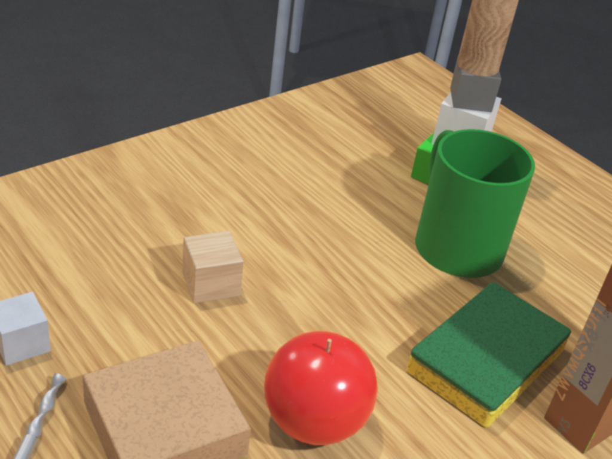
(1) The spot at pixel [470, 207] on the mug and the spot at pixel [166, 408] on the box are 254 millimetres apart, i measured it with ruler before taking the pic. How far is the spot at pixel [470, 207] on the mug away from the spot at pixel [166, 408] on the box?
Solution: 254 millimetres.
